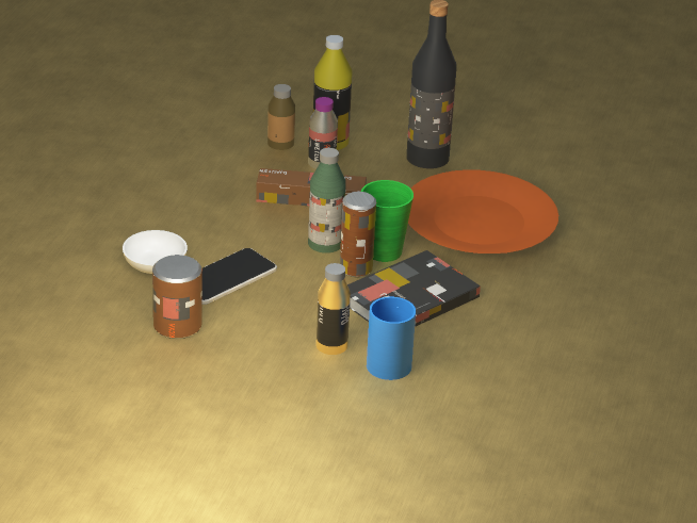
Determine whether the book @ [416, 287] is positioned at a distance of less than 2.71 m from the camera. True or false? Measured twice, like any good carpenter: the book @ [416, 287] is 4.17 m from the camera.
False
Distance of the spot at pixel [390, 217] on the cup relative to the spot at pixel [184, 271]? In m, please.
0.5 m
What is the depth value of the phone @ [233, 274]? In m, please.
4.21 m
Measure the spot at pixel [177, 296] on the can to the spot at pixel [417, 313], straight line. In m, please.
0.5 m
